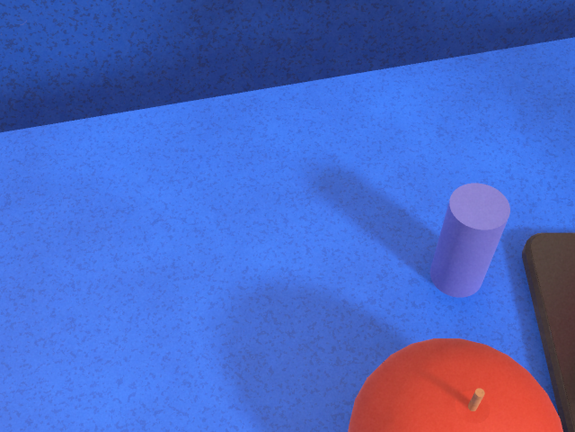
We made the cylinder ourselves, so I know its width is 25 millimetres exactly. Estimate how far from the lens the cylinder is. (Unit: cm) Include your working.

Physical span ~ 2.5 cm (as stated)
Edge pixels: (441, 229), (494, 251)
Span in the image = sqrt((494 - 441)**2 + (251 - 229)**2) = 57 px
Focal length ~ 680 px
Distance = focal length * physical span / span in the image = 680 * 2.5 / 57 = 29.8 cm
